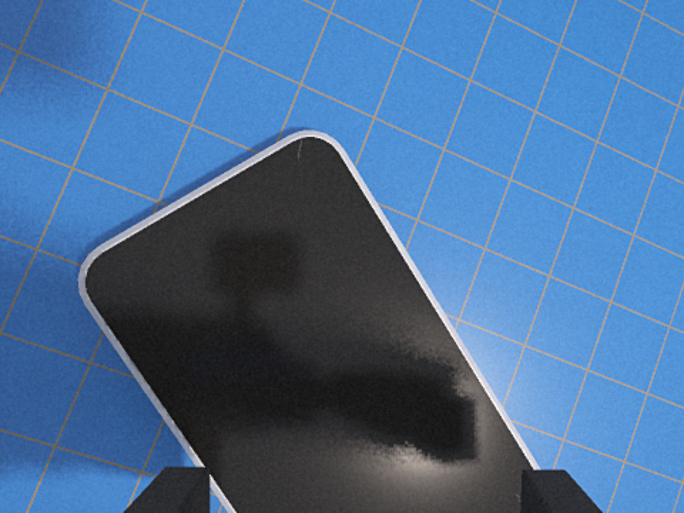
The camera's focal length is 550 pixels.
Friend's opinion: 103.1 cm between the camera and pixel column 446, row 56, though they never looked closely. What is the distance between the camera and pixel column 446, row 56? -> 15.2 cm
